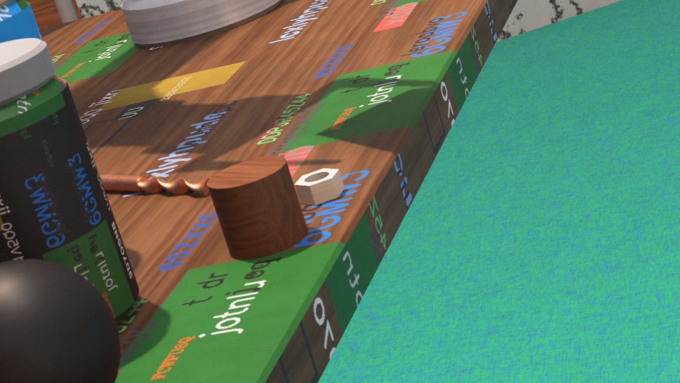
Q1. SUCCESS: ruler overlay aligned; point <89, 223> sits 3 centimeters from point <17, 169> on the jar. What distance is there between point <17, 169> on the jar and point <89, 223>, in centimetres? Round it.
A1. 3 centimeters

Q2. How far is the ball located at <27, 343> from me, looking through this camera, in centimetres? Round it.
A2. 43 centimeters

